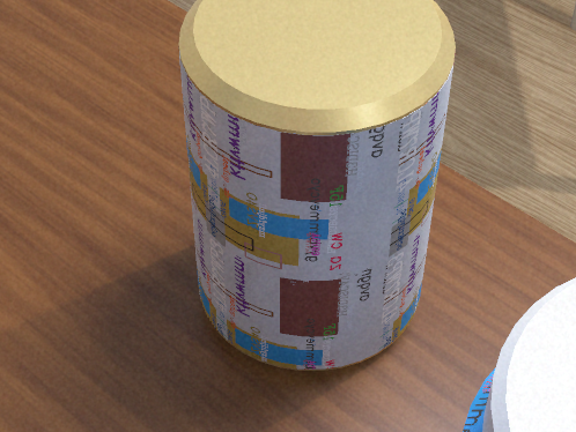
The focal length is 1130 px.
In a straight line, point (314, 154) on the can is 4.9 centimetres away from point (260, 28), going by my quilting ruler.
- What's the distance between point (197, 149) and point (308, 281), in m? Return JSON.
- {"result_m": 0.06}
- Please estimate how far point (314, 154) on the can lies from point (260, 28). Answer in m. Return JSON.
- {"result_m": 0.049}
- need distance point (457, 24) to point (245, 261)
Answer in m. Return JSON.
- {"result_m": 1.925}
